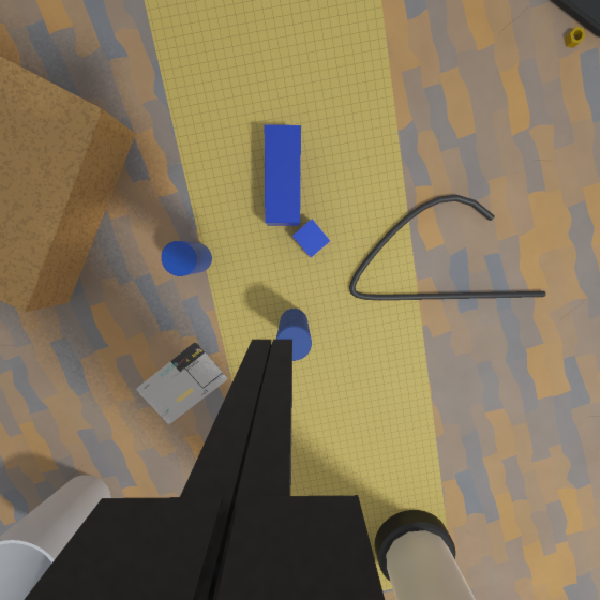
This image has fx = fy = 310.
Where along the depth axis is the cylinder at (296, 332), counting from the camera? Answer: about 24.5 cm
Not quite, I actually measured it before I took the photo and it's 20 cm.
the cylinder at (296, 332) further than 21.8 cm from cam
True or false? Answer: false
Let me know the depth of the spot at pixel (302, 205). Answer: about 25 cm
